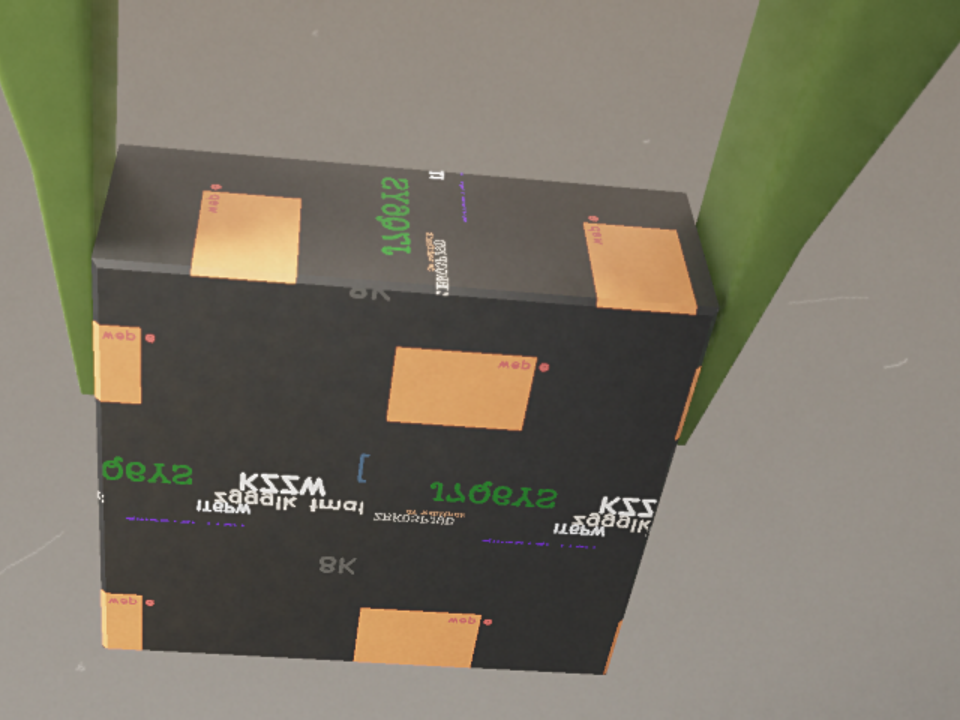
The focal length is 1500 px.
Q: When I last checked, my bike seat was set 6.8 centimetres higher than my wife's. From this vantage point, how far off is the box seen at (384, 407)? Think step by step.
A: True size ~ 7.9 cm
Opposite edges: (96, 394), (675, 444)
Size in pixels = sqrt((675 - 96)**2 + (444 - 394)**2) = 581 px
Depth = focal length * true size / size in pixels = 1500 * 7.9 / 581 = 20.4 cm
